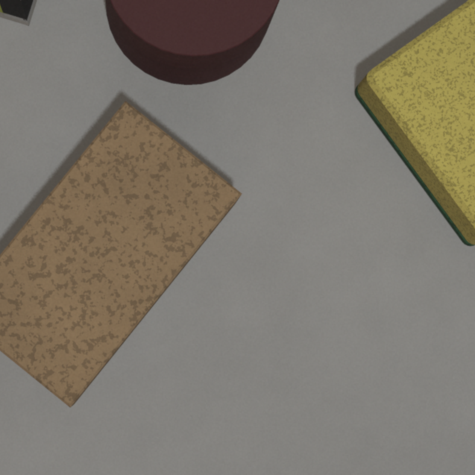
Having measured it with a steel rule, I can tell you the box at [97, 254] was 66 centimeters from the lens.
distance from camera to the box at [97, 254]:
66 centimeters
